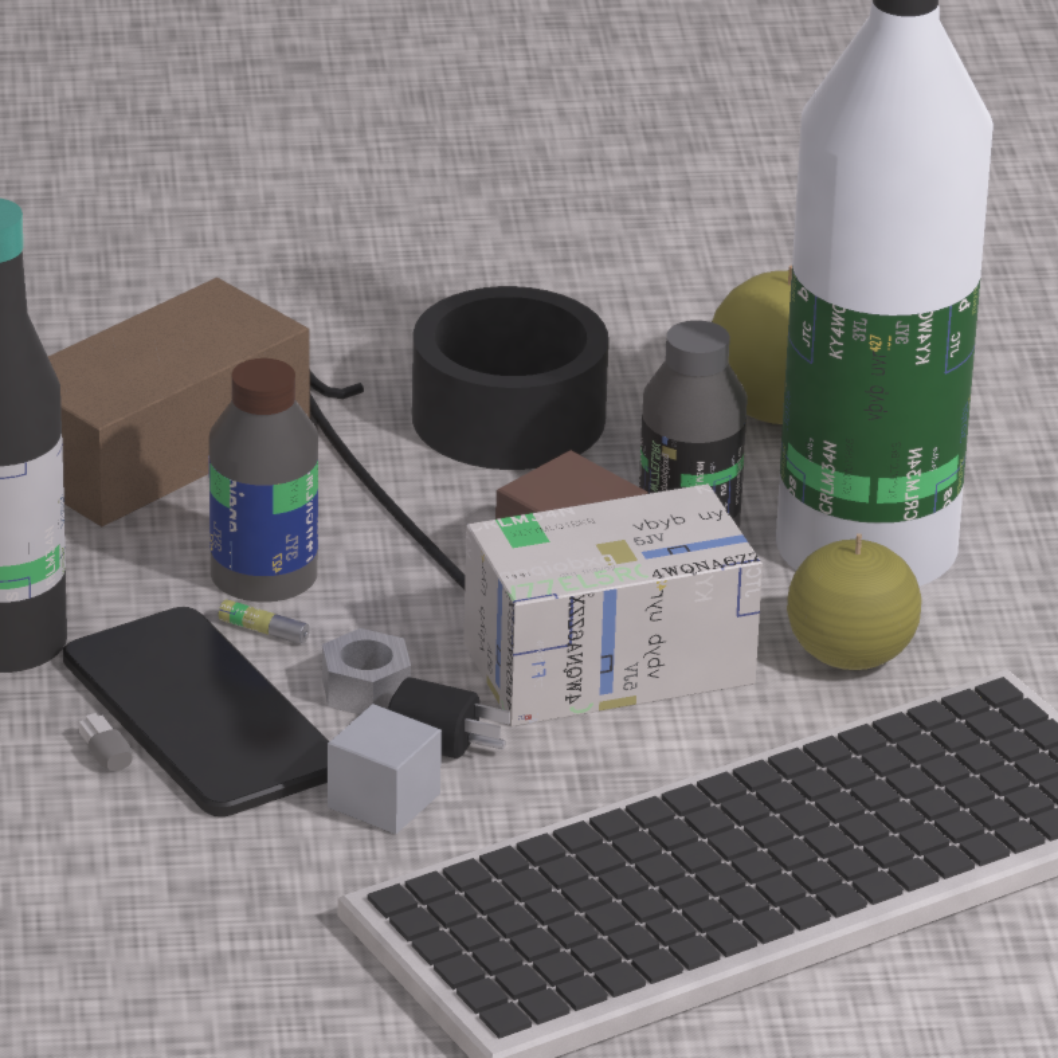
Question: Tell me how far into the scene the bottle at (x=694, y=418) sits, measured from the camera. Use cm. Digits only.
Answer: 256

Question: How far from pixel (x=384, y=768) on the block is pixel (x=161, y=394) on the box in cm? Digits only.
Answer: 30

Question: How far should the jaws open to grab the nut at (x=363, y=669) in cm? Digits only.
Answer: 4

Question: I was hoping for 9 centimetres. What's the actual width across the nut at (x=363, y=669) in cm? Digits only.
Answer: 4

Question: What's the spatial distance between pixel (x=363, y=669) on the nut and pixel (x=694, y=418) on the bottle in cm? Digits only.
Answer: 20

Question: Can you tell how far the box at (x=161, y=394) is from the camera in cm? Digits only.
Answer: 262

